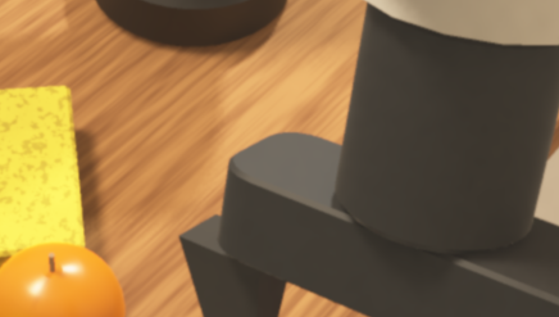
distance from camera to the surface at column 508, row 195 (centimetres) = 41
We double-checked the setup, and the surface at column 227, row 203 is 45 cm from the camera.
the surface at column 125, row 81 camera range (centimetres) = 80
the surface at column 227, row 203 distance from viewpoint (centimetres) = 45
